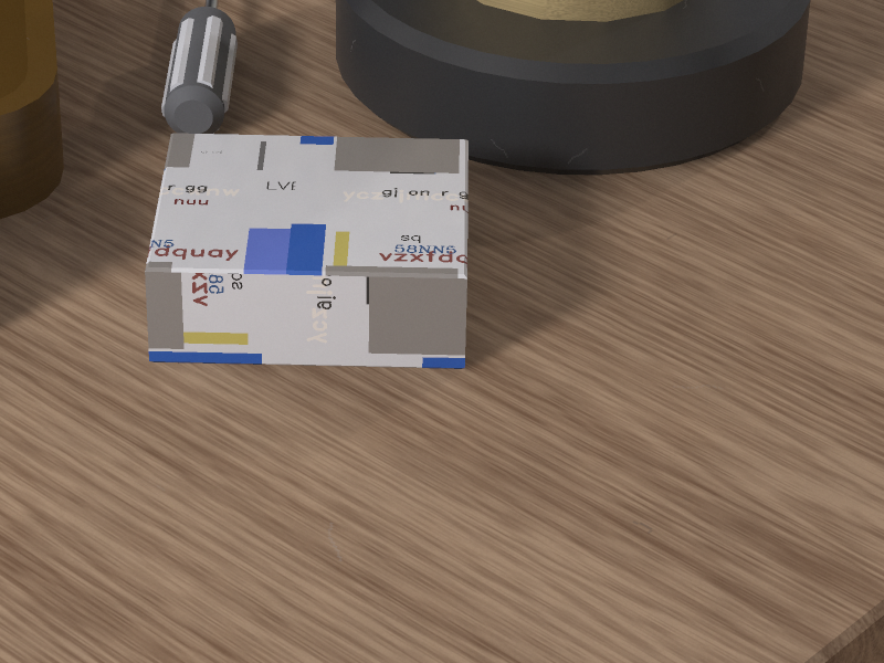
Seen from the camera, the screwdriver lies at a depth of 774 mm.
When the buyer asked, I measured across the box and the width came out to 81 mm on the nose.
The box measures 81 mm across.
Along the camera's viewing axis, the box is 699 mm out.
